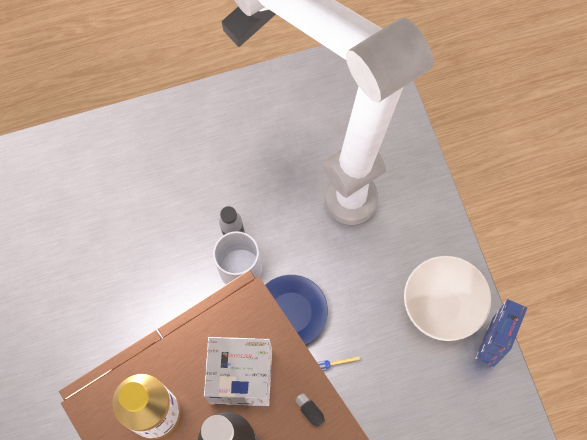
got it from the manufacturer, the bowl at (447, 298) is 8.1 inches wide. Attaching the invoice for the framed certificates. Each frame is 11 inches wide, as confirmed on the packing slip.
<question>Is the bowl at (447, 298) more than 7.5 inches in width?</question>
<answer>Yes</answer>
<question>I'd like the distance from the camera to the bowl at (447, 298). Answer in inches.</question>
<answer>Depth: 88.9 inches.</answer>
